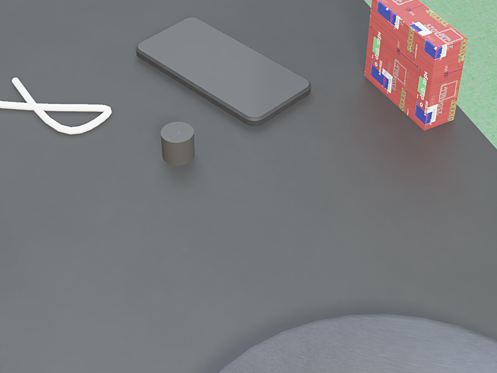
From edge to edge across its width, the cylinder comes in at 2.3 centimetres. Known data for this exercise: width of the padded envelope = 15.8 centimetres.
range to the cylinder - 69.8 centimetres.
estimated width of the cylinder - 2.3 centimetres.
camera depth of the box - 71.5 centimetres.
